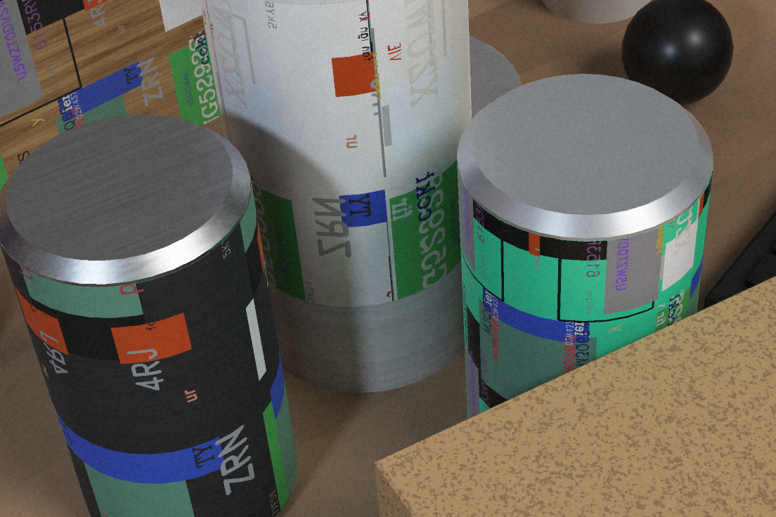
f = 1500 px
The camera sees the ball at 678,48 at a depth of 56 centimetres.
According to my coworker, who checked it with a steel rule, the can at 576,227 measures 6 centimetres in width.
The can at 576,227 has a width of 6 centimetres.
